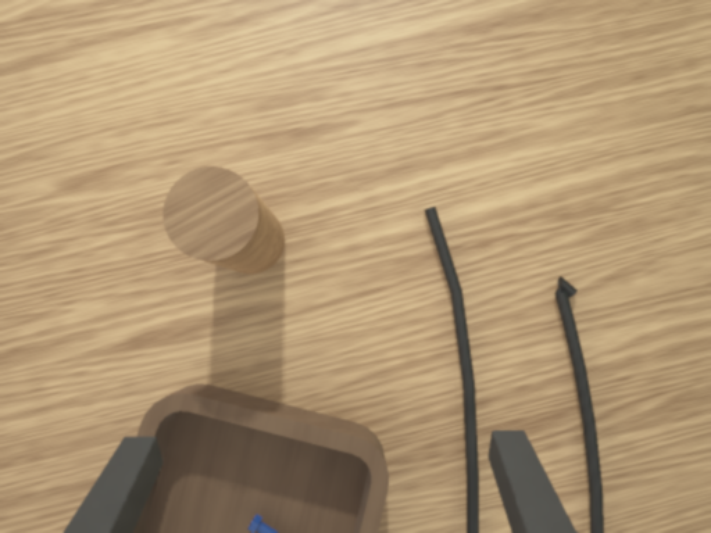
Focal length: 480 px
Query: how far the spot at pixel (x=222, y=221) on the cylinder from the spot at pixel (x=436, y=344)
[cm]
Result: 10.8
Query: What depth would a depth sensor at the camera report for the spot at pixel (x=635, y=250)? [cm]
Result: 21.3
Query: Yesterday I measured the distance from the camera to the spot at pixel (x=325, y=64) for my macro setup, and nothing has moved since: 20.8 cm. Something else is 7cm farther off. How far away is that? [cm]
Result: 27.8
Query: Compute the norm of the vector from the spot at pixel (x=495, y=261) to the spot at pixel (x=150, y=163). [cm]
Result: 15.1
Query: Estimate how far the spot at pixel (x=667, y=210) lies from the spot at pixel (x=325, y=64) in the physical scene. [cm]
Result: 15.9
